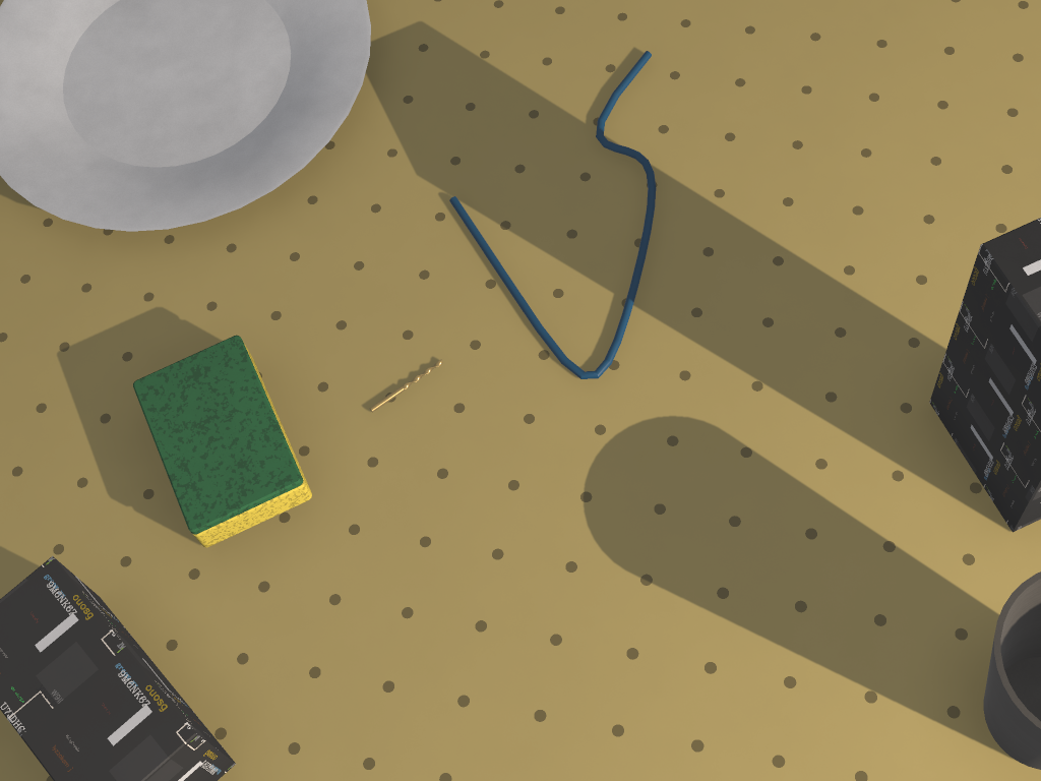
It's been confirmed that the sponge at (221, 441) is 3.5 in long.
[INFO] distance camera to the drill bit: 29 in
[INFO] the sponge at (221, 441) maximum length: 3.5 in
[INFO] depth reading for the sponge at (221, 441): 27.9 in
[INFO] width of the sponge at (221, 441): 2.3 in
